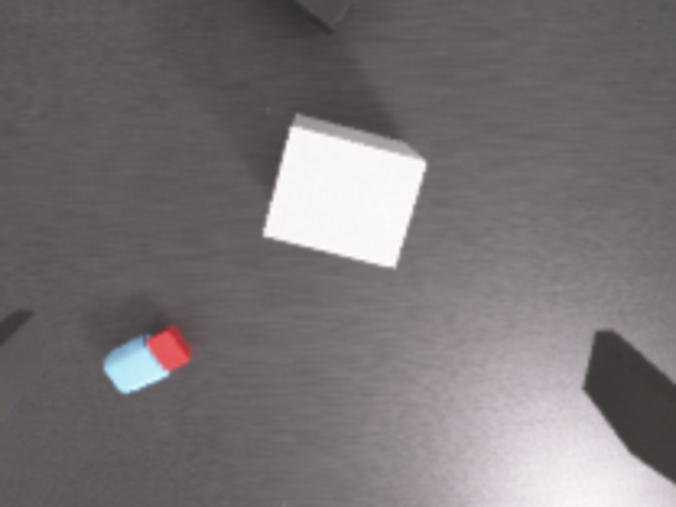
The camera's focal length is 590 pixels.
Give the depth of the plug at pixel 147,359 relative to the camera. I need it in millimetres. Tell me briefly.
I'd say 258 millimeters.

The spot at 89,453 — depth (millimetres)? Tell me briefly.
Its depth is about 292 millimeters.

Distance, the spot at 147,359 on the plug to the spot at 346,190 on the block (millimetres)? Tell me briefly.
About 127 millimeters, straight-line.

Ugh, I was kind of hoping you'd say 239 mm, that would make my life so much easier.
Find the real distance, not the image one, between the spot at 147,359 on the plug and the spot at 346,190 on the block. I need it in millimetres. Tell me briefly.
Roughly 127 millimeters in a straight line.

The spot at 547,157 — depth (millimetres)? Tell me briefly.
Roughly 249 millimeters from the viewpoint.

